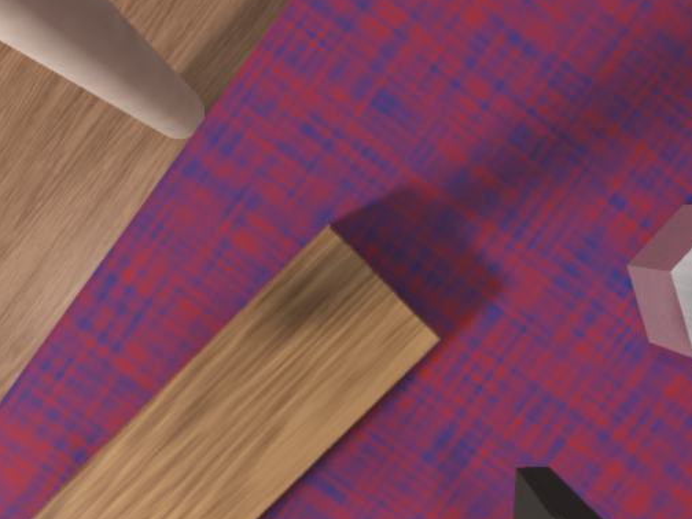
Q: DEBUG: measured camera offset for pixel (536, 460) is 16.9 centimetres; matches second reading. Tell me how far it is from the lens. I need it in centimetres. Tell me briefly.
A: The camera is 16.9 centimeters from pixel (536, 460).
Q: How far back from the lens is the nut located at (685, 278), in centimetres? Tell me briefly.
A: 14.7 centimeters from the camera.
